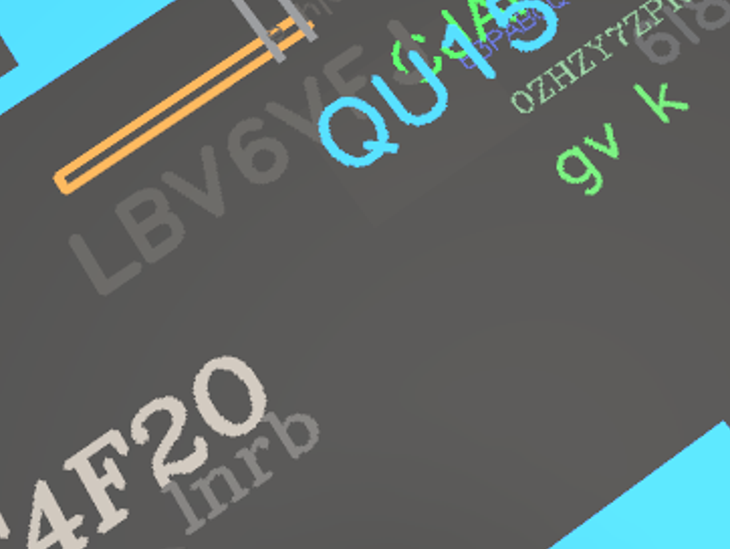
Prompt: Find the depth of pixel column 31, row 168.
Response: 0.278m

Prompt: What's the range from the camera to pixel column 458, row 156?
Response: 0.256m

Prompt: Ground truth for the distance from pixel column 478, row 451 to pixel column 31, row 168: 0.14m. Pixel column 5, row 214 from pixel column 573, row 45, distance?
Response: 0.154m

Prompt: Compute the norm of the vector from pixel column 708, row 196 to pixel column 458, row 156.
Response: 0.062m

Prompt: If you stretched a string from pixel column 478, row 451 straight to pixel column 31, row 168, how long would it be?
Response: 0.14m

